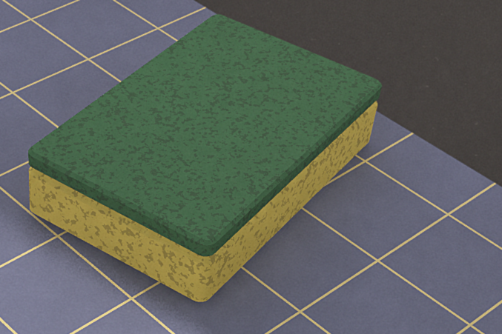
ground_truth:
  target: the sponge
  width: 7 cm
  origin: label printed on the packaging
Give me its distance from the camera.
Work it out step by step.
Real size = 7.0 cm (your figure)
Edge pixels: (133, 73), (283, 225)
Apparent size = √((283 - 133)² + (225 - 73)²) = 214 px
Focal length ≈ 1150 px
Distance from the camera = focal length · real size / apparent size = 1150 · 7.0 / 214 = 37.6 cm
